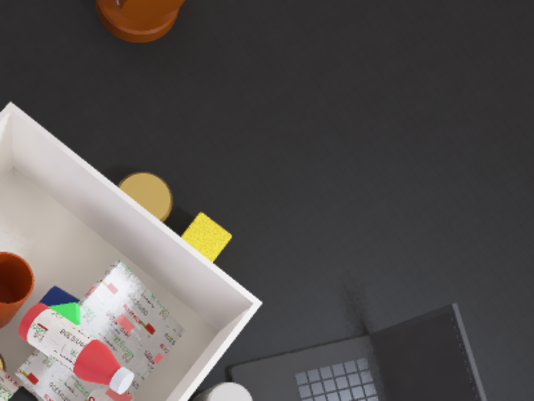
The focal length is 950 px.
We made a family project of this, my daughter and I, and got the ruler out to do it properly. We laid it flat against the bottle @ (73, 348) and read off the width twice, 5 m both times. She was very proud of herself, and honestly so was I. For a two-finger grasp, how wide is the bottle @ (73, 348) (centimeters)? I think there's been a mix-up: it looks like 5 centimeters, not 5 m.
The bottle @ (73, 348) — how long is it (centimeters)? 15.6 centimeters
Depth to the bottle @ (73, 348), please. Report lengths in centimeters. 114.2 centimeters
